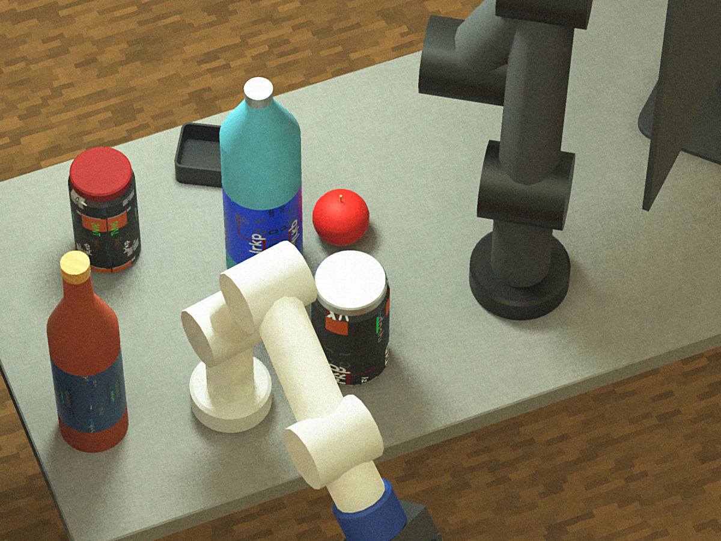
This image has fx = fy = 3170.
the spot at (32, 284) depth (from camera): 359 cm
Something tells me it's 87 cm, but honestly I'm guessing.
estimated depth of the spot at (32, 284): 359 cm
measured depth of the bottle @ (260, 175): 341 cm
